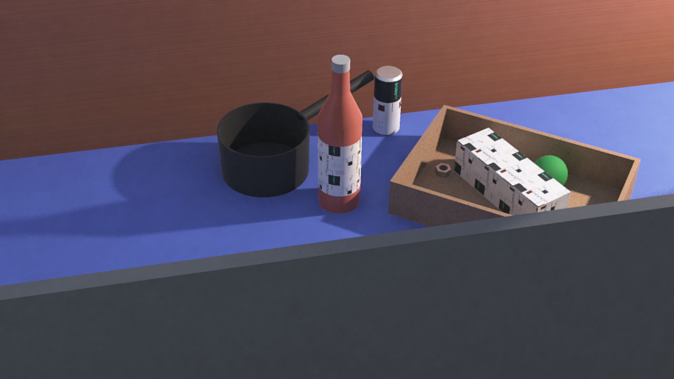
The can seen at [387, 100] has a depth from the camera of 2 meters.
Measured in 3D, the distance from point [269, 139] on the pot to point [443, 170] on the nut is 0.3 meters.
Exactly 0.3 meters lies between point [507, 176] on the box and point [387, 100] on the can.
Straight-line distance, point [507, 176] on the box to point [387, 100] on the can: 0.3 meters.
